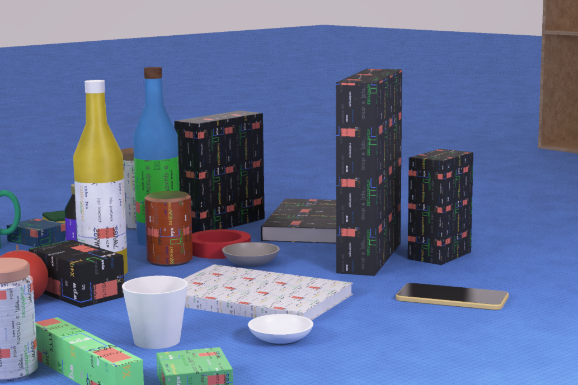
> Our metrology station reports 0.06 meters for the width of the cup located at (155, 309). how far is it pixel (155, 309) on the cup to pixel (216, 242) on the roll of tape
0.46 meters
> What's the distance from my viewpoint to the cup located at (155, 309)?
1.23 meters
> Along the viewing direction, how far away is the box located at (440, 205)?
1.54 meters
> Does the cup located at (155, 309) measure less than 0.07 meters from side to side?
yes
